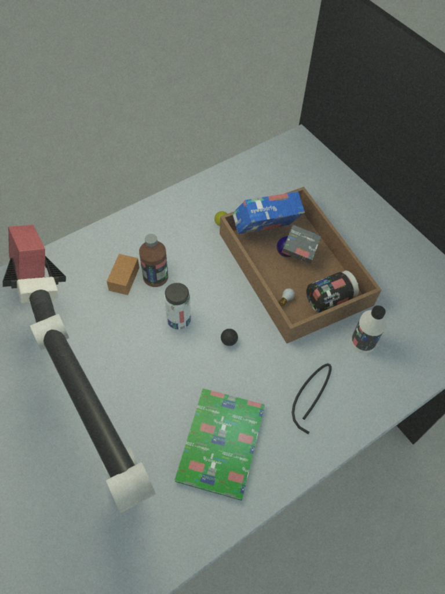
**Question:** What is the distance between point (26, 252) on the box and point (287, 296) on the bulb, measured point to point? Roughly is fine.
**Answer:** 0.6 metres

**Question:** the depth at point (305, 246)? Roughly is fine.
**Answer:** 1.5 metres

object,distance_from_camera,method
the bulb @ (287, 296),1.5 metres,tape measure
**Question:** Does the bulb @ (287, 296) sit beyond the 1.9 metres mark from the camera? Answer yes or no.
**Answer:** no

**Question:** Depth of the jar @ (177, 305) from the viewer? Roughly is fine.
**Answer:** 1.4 metres

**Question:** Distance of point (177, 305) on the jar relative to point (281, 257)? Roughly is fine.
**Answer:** 0.4 metres

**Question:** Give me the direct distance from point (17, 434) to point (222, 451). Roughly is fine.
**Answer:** 0.5 metres

